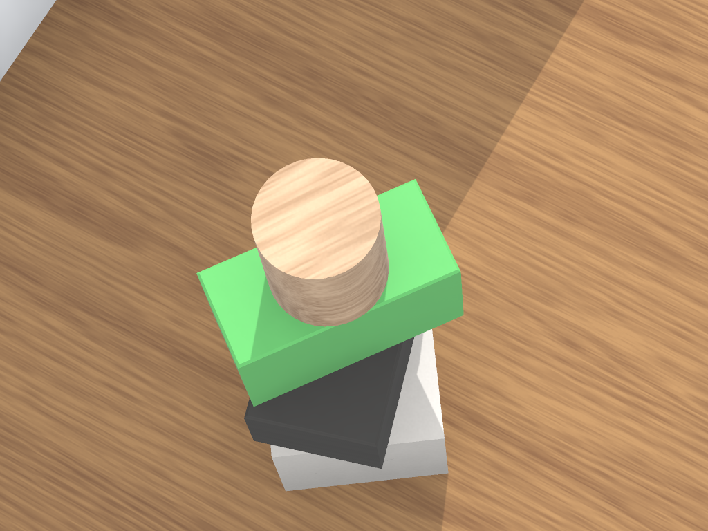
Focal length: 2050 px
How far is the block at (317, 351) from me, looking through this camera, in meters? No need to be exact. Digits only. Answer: 0.53
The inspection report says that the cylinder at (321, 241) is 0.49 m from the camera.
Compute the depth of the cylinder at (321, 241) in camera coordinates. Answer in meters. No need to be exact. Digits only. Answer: 0.49
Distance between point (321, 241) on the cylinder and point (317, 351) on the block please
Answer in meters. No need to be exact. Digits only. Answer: 0.05
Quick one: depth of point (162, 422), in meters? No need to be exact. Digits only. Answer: 0.62
